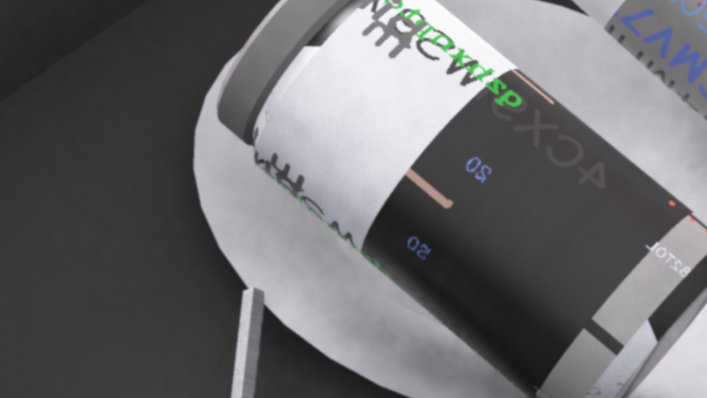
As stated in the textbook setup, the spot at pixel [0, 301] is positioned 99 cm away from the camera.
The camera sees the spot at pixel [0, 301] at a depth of 99 cm.
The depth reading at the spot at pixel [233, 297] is 101.5 cm.
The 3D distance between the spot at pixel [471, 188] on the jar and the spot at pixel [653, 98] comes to 22.5 cm.
